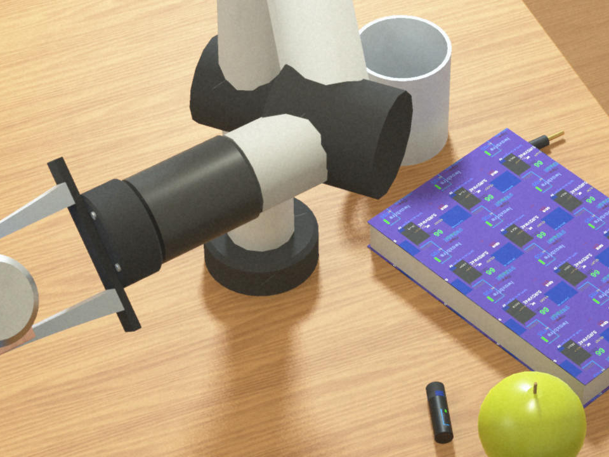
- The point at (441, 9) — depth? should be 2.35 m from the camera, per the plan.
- The point at (441, 9) sits about 2.08 m away.
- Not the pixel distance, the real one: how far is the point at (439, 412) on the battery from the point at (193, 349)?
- My estimate is 0.2 m.
